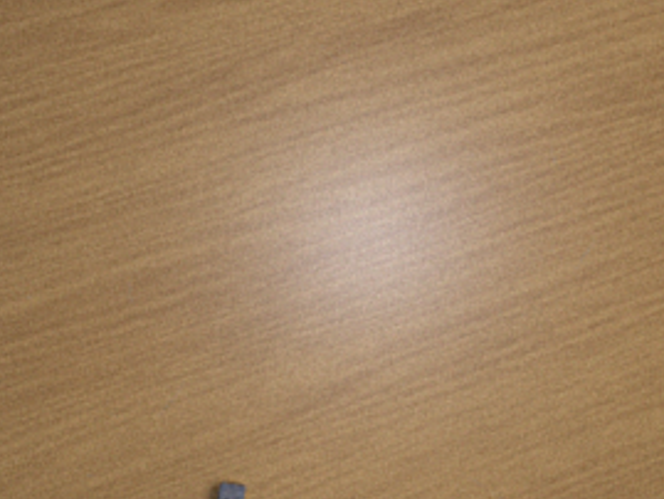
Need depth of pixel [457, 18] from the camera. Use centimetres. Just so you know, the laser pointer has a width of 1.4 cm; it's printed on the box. ~29.1 cm
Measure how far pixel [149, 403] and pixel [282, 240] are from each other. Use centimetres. ~7.1 cm
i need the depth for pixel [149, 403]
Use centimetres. ~24.6 cm
